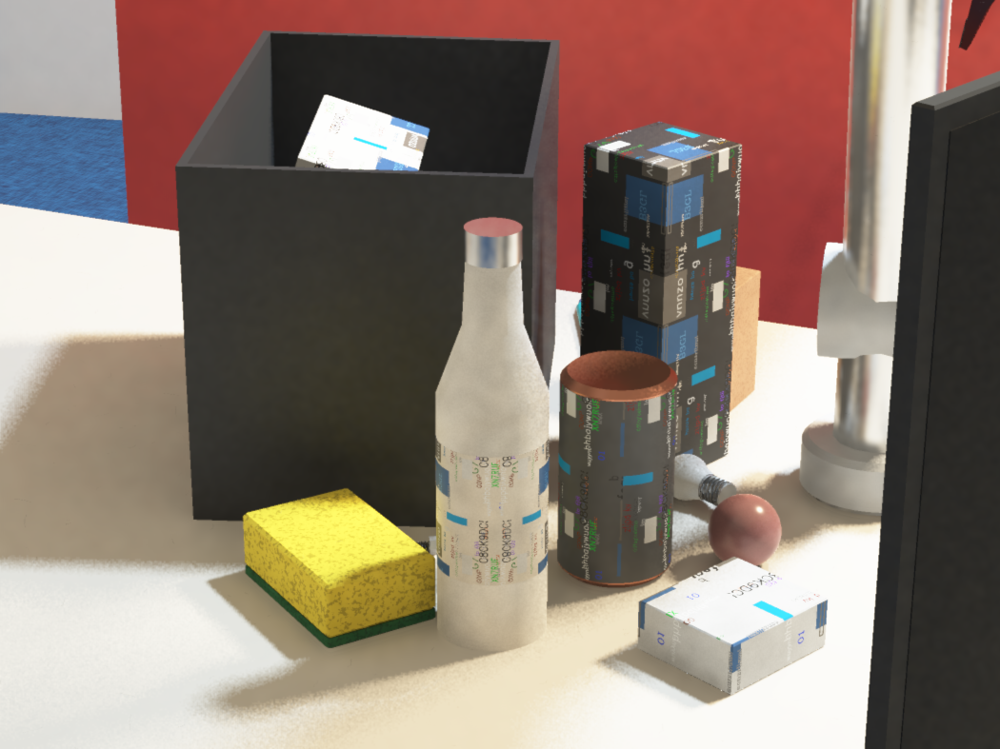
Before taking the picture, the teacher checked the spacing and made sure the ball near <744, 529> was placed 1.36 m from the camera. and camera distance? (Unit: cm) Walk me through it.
Depth: about 136.0 cm (given)
So the depth is 136.0 cm.
